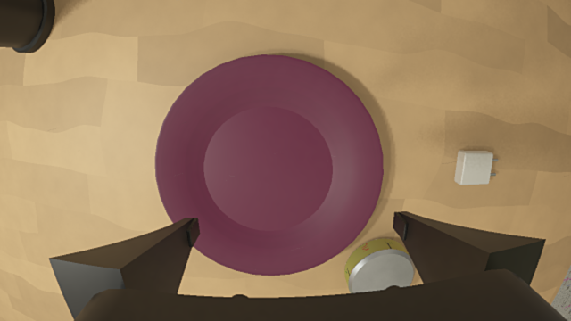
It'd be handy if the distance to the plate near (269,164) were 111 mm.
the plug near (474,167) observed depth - 302 mm
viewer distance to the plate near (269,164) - 315 mm
